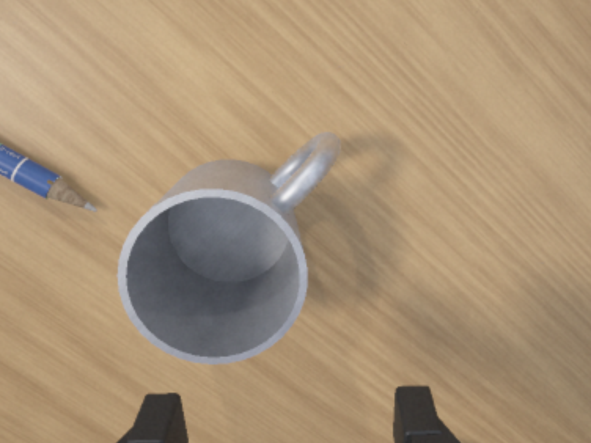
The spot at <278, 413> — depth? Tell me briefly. Somewhere near 309 millimeters.
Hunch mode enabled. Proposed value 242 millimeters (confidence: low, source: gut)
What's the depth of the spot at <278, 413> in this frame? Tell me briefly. 309 millimeters or so.
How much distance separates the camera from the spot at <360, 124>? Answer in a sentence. The spot at <360, 124> sits about 271 millimeters away.
